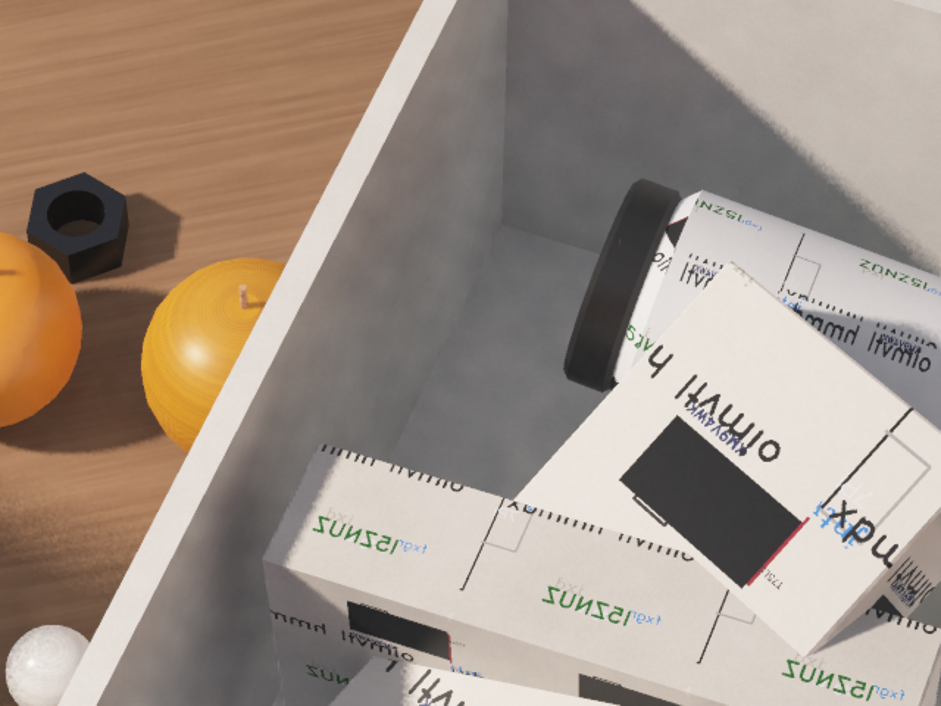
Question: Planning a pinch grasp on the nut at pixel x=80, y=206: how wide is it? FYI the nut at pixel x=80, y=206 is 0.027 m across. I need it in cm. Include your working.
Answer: Physical span = 2.7 cm (as stated)
Answer: 2.7 cm
